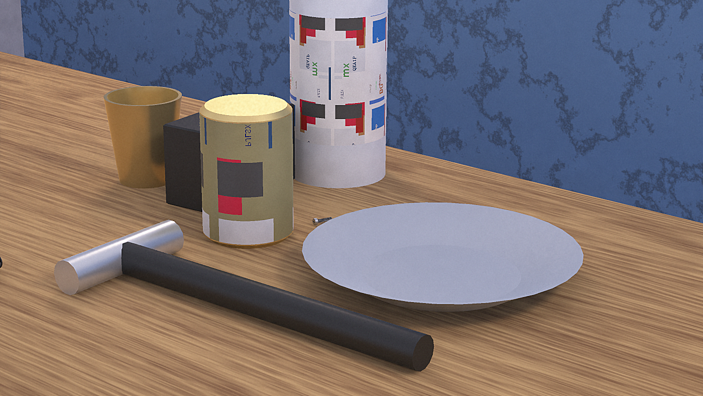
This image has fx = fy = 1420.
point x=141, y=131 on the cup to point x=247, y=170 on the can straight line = 0.179 metres
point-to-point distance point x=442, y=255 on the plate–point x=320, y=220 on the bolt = 0.126 metres
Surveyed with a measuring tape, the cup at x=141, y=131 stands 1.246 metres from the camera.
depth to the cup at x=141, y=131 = 1.246 metres
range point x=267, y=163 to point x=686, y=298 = 0.335 metres
